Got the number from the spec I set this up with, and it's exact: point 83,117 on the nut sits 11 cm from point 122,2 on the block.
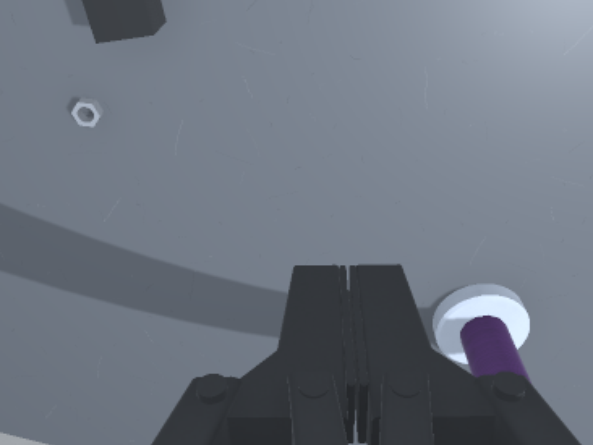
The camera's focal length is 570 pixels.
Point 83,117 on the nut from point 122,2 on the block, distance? It's 11 cm.
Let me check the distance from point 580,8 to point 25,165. It comes to 43.1 cm.
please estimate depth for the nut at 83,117 The camera is 43.2 cm from the nut at 83,117.
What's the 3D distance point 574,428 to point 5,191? 61.2 cm
